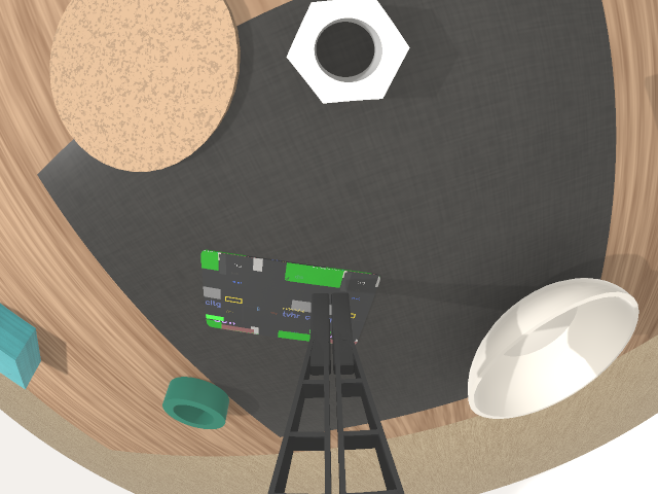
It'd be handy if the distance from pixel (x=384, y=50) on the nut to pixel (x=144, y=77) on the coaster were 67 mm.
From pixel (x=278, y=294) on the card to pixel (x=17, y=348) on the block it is 225 mm.
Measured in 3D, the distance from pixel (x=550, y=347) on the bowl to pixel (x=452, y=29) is 208 mm.
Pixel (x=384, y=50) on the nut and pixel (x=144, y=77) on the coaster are 85 mm apart.
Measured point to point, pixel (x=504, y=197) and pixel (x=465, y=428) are 1985 mm apart.
